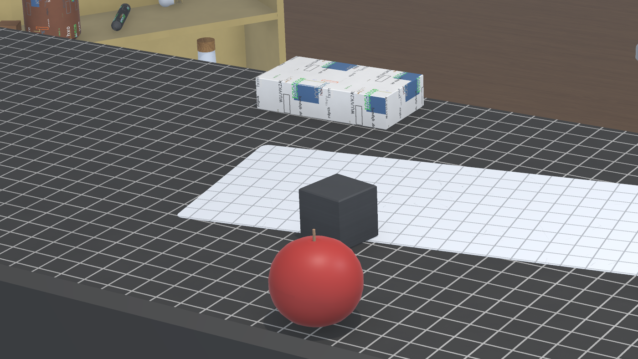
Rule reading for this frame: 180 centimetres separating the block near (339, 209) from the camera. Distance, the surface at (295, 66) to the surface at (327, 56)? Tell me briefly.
It comes to 274.4 centimetres.

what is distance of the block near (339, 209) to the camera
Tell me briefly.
180 centimetres.

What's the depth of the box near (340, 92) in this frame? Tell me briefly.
The camera is 213.6 centimetres from the box near (340, 92).

